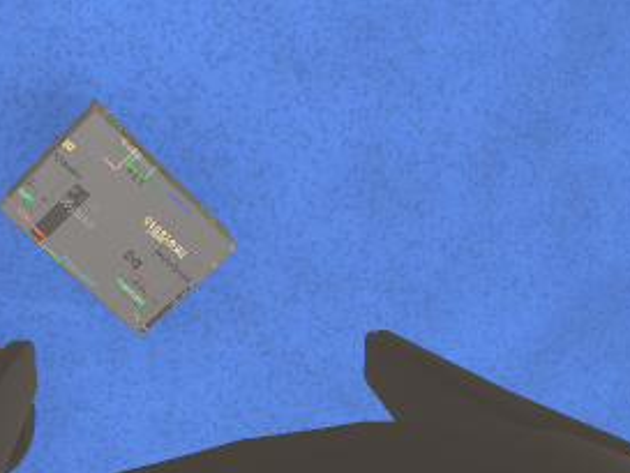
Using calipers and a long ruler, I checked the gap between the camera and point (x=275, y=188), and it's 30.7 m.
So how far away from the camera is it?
Roughly 30.7 centimetres. The 30.7 m figure must have the wrong number or unit.
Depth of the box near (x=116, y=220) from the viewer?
26.5 centimetres
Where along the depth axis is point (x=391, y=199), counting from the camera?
32.4 centimetres
